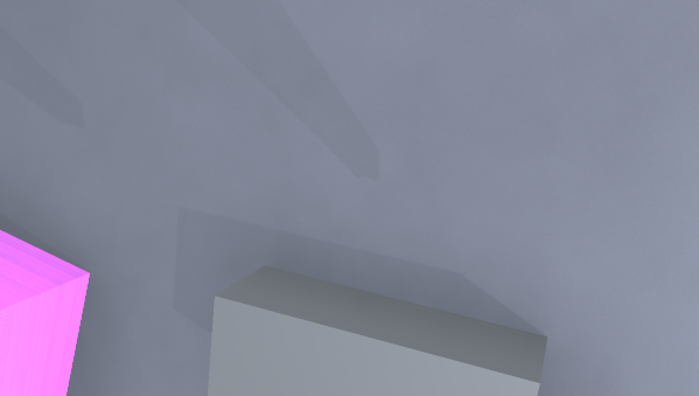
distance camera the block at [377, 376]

8.8in

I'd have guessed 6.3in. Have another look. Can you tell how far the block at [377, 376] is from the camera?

8.8in

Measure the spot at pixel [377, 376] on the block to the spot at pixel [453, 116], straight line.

3.9in

